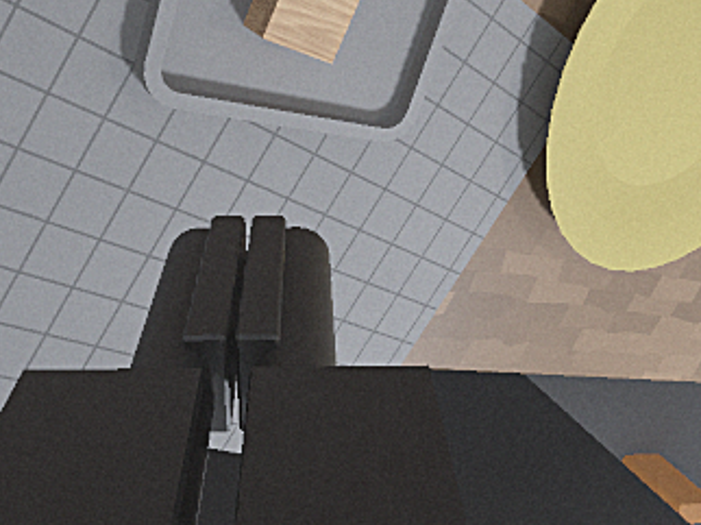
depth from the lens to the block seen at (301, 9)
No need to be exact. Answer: 35 centimetres
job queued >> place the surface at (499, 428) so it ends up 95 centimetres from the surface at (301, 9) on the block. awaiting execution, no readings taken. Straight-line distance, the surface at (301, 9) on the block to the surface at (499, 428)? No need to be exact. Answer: 99 centimetres
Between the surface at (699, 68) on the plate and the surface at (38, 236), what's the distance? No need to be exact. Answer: 43 centimetres
